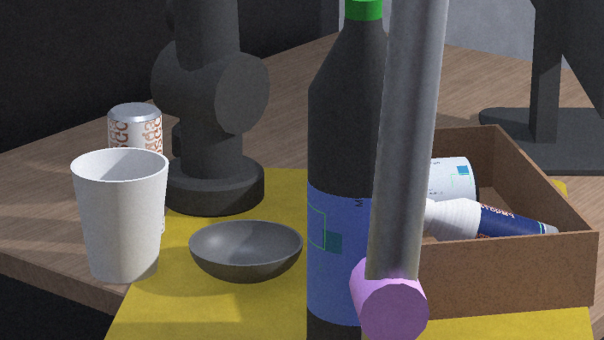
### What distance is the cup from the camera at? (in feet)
4.4 ft

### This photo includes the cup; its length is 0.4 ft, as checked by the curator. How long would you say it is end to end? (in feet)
0.4 ft

